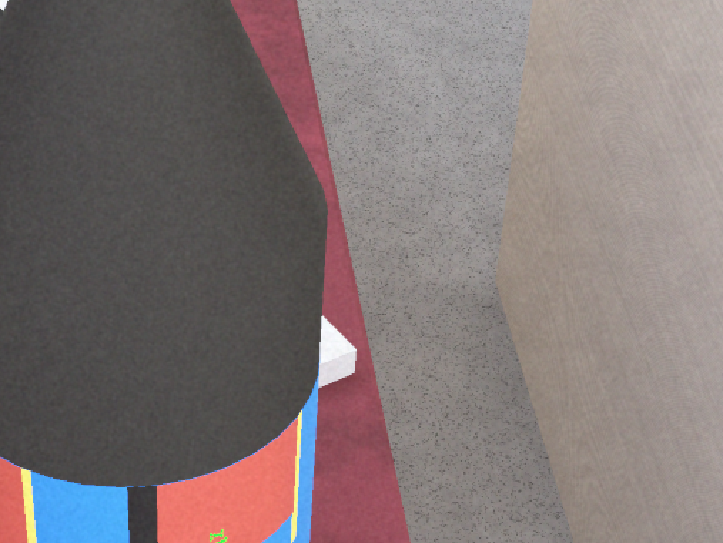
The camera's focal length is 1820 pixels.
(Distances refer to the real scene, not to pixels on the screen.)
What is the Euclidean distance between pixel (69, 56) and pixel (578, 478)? ~123.5 cm
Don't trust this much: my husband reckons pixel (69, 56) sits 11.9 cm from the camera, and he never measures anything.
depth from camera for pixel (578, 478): ~149.7 cm
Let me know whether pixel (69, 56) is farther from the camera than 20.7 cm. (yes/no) yes
